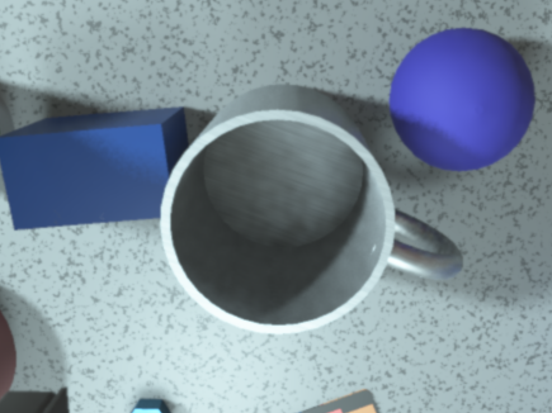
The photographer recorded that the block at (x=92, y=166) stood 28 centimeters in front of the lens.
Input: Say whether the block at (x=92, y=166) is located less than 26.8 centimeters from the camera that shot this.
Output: No.
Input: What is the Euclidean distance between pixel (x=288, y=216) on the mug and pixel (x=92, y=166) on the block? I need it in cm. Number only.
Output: 10.1
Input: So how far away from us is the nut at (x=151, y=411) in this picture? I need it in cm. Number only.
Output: 36.2
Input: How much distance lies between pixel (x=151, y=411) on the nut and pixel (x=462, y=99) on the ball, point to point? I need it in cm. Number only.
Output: 22.7
